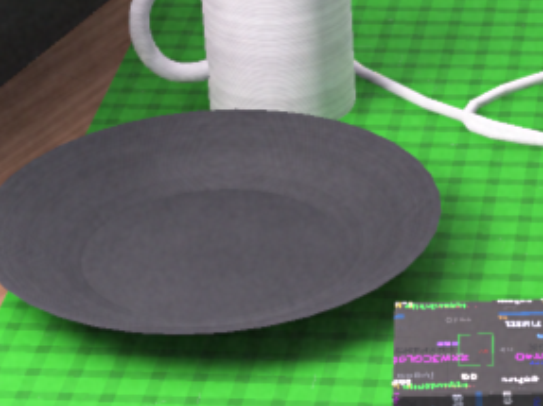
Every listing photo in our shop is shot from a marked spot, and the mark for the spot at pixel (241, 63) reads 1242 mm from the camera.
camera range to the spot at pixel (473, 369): 920 mm
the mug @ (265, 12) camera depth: 1224 mm
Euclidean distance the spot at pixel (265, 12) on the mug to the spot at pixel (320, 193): 99 mm
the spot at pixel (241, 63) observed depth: 1242 mm
